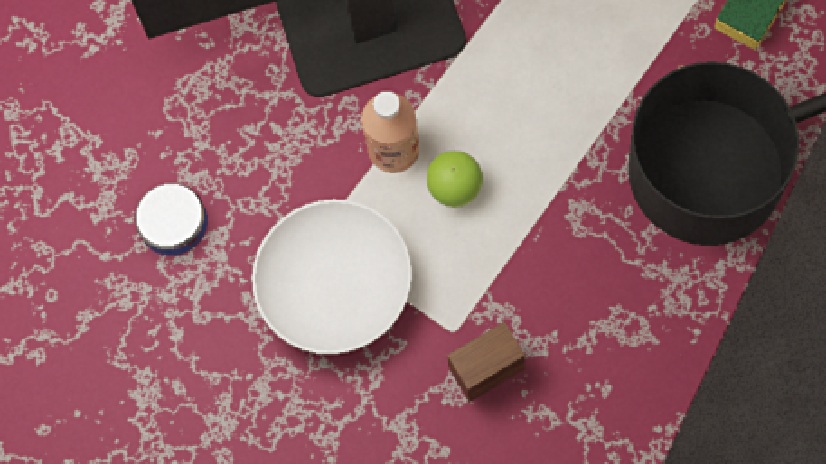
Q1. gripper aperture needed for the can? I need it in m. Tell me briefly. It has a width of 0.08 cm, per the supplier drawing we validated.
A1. About 0.08m, going by the photo. Is 0.08 cm a typo?

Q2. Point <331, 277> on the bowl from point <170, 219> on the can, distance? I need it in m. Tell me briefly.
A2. Roughly 0.21m in a straight line.

